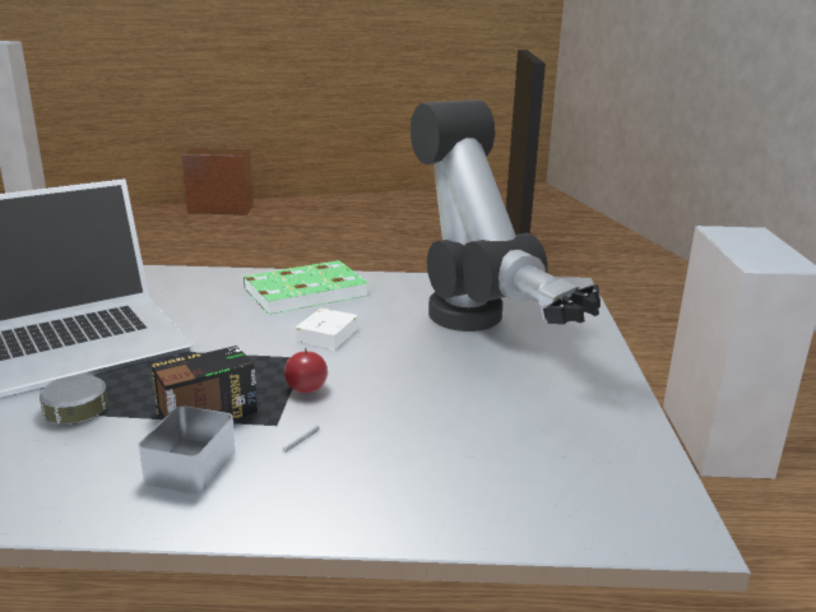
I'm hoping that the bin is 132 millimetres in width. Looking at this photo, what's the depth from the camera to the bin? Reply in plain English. Along the camera's viewing axis, the bin is 1006 millimetres out.
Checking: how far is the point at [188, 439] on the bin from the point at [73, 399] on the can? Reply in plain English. The vector from the point at [188, 439] on the bin to the point at [73, 399] on the can has a length of 169 millimetres.
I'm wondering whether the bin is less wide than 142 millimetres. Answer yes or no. Yes
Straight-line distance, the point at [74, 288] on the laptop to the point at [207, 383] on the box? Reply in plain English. The 3D distance between the point at [74, 288] on the laptop and the point at [207, 383] on the box comes to 474 millimetres.
